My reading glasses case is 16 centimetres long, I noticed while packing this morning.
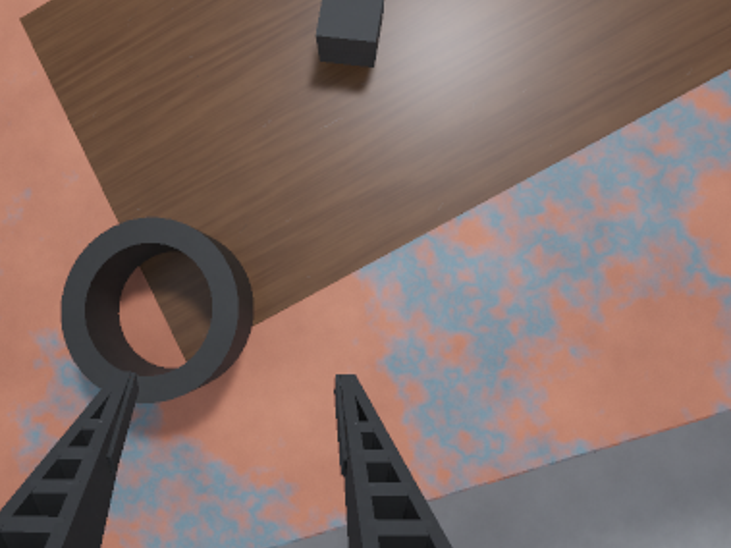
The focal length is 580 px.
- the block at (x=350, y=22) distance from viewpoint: 34 centimetres
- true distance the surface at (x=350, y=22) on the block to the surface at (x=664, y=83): 19.7 centimetres
